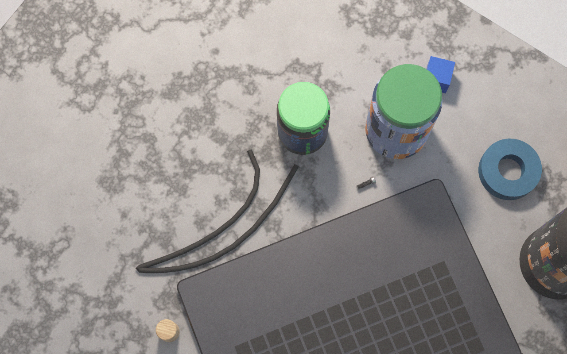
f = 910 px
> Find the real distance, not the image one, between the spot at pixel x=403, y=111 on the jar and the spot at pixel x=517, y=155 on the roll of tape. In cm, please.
approx 18.7 cm
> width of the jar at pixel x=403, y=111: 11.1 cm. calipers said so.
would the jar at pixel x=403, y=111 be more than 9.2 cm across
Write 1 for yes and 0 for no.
1
